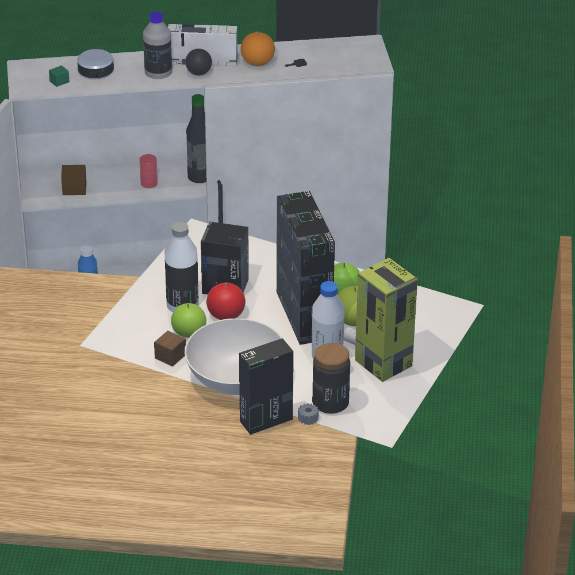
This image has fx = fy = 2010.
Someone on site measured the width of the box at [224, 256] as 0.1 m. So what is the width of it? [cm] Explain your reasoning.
Real span ≈ 10.0 cm (from the question)
No estimate is needed, so the answer is 10.0 cm.
